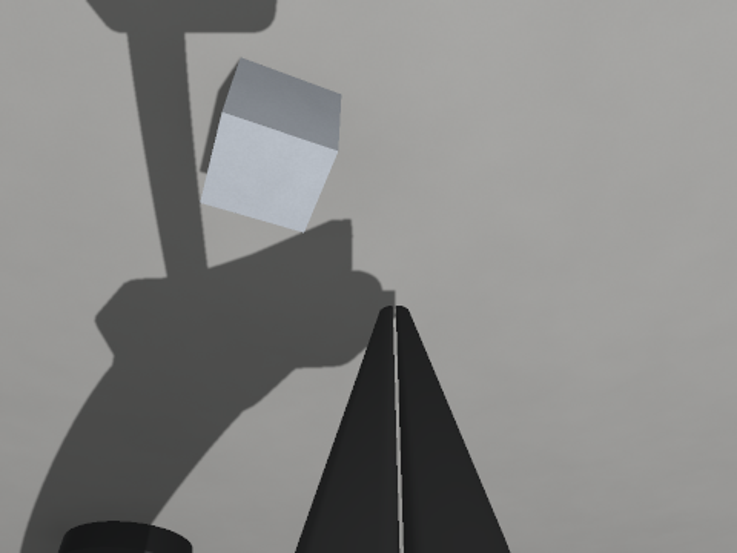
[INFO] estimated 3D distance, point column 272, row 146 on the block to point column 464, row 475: 9.4 cm
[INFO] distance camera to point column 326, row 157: 15.4 cm
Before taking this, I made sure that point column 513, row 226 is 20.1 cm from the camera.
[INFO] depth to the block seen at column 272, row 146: 14.4 cm
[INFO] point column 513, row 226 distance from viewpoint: 20.1 cm
